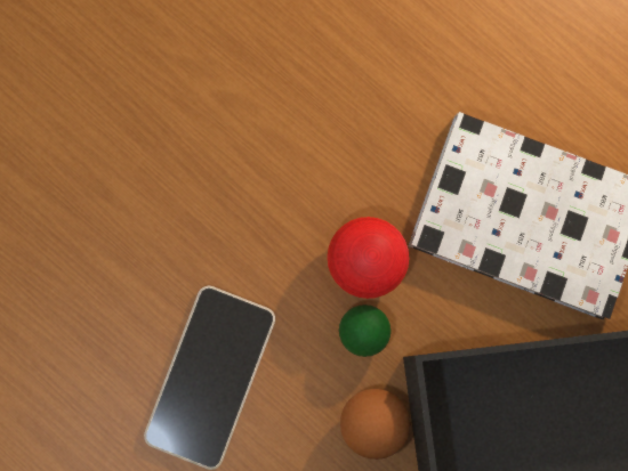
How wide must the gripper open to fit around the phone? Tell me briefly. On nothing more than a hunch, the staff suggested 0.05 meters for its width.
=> Somewhere near 0.07 meters.
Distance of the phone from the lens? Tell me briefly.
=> It's roughly 1.57 meters from the lens.
